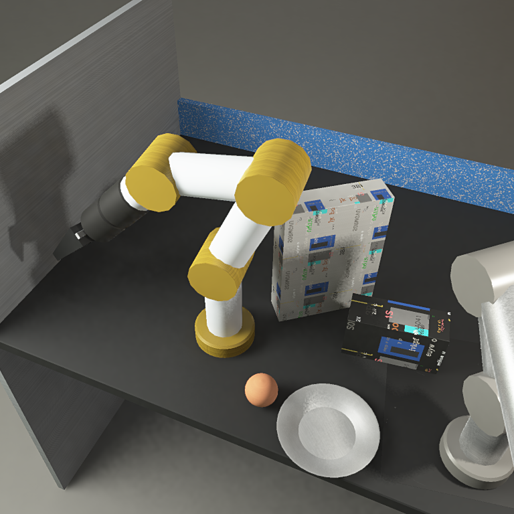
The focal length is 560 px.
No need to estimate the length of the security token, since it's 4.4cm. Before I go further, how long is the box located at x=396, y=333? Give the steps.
Depth ≈ 97.2 cm
Edges: (347, 323), (448, 344)
Apparent size = sqrt((448 - 347)^2 + (344 - 323)^2) = 103 px
Real size = depth * apparent size / focal length = 97.2 * 103 / 560 = 17.9 cm
